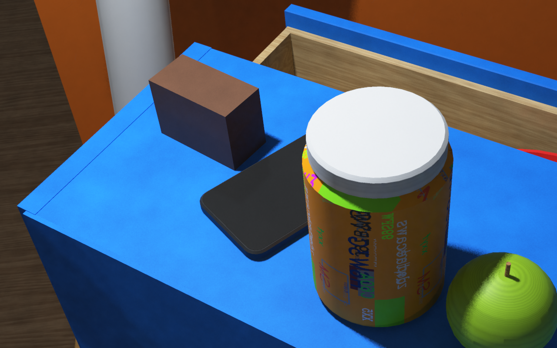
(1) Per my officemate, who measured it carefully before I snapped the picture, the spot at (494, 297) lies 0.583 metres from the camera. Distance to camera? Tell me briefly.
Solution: The depth is 0.583 metres.
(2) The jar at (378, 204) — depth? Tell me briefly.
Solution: It's 0.557 metres away.
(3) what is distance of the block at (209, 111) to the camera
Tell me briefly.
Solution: The camera is 0.754 metres from the block at (209, 111).
